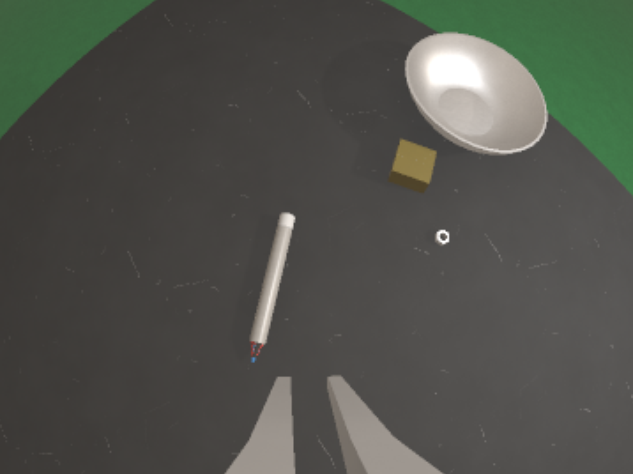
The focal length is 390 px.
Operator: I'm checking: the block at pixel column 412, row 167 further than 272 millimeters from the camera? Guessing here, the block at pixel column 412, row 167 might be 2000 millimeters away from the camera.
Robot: yes
